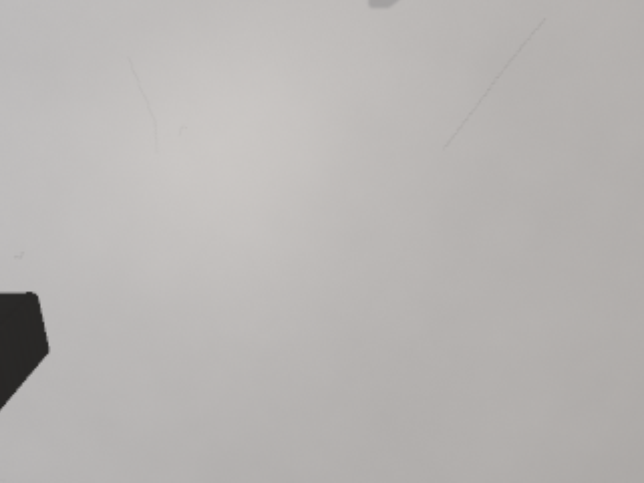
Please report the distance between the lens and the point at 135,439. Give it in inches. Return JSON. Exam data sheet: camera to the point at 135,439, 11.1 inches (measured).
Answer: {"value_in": 11.1}
